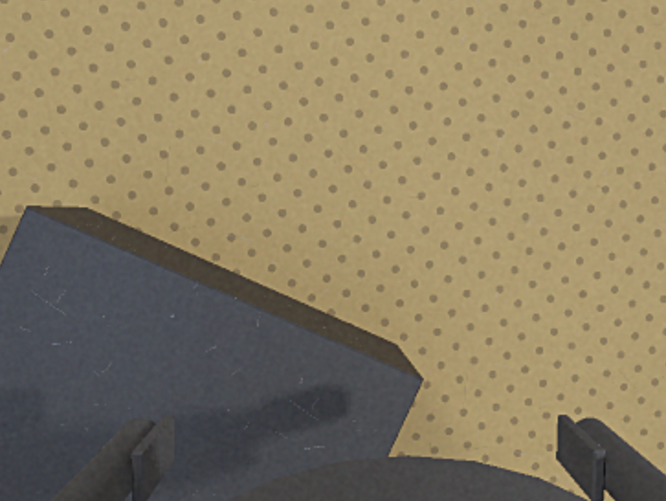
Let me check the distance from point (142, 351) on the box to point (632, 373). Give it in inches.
8.5 in
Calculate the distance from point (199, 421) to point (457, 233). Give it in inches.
5.4 in
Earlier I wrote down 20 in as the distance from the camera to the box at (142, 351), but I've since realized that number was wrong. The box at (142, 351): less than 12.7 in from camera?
yep
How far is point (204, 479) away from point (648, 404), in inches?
8 in
